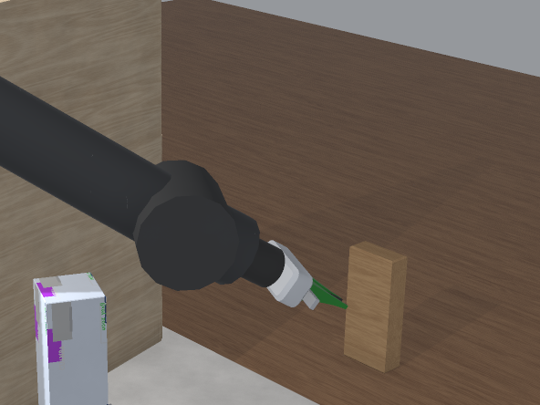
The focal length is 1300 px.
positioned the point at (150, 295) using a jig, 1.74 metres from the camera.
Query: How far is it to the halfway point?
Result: 0.87 metres
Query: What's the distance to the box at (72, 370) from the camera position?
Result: 1.43 metres
